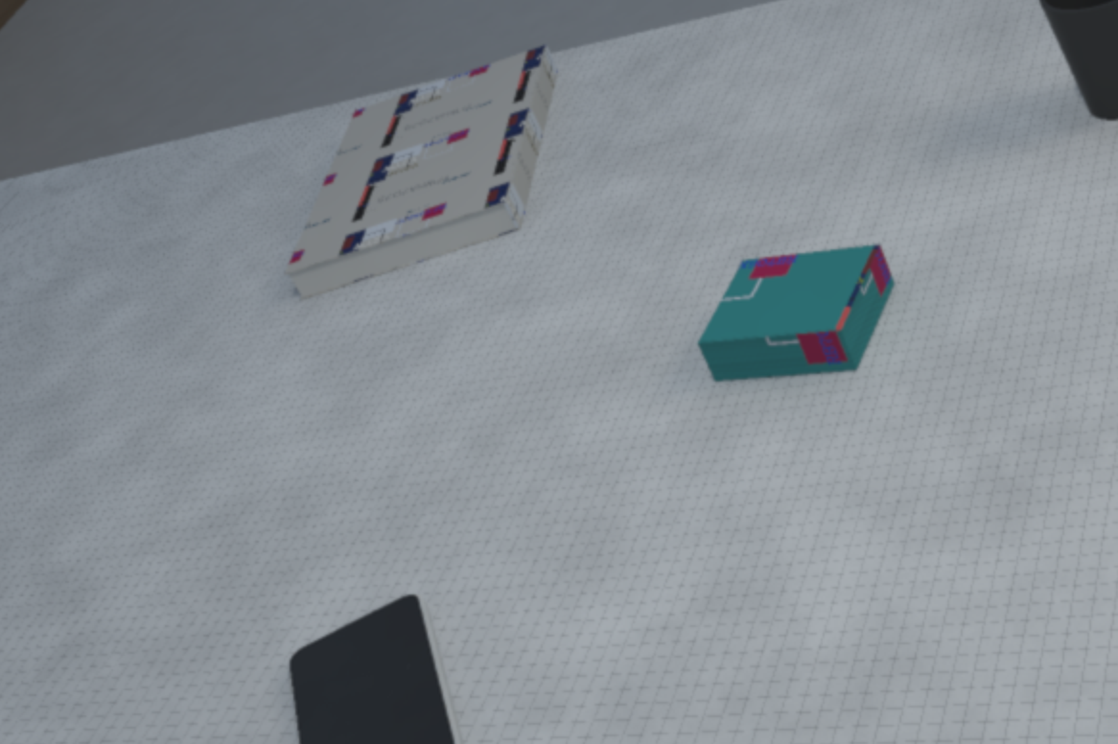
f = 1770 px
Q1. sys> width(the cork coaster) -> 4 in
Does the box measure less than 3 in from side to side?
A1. no

